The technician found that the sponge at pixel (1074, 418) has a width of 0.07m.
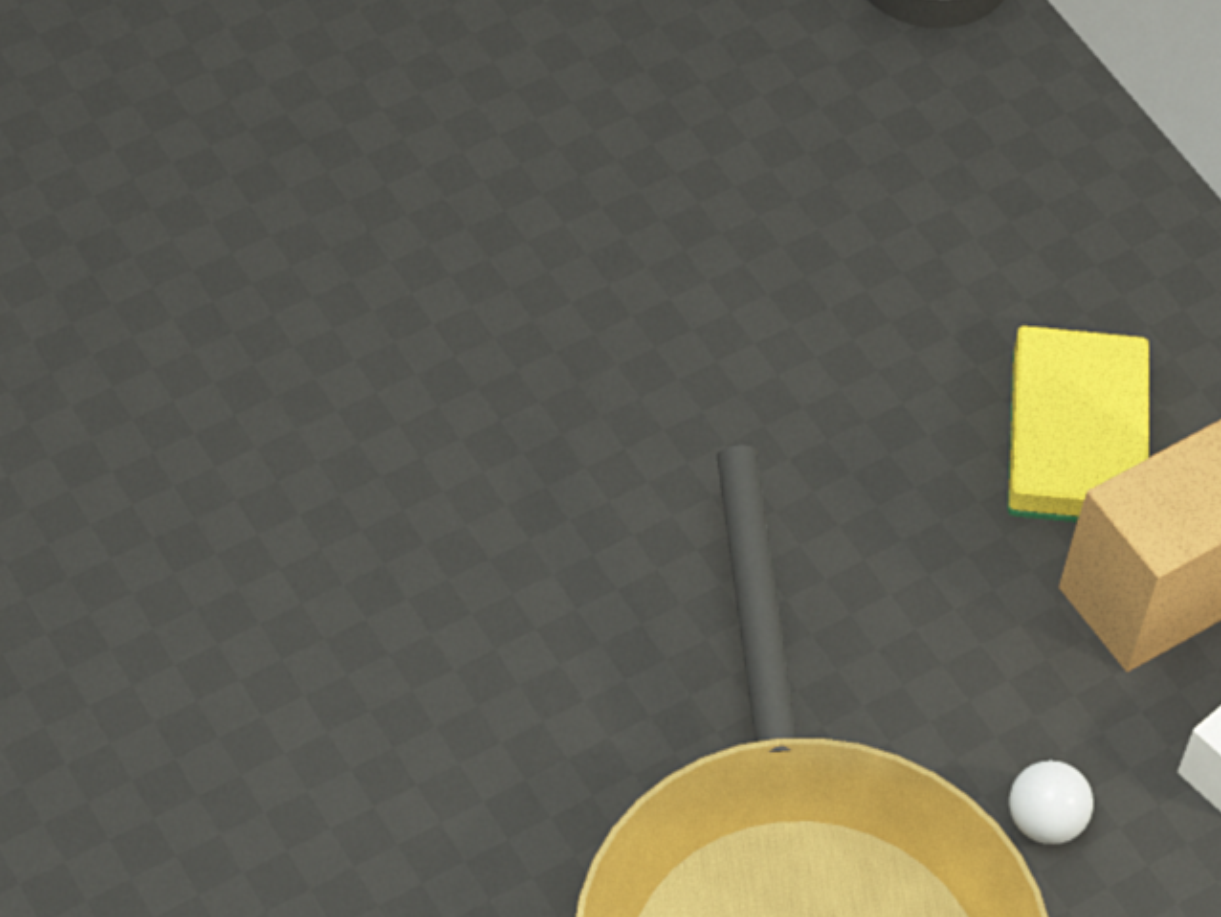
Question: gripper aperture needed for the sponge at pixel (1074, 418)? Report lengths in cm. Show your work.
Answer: Physical span ≈ 7.0 cm (as stated)
So the width is 7.0 cm.
